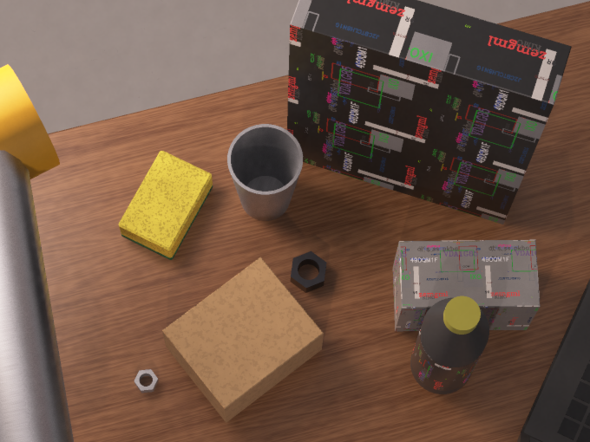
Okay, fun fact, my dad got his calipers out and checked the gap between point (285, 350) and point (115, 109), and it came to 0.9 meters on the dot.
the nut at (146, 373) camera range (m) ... 1.2
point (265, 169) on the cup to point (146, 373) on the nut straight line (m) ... 0.2
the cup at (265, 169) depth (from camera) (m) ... 1.3
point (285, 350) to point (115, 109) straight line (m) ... 0.9
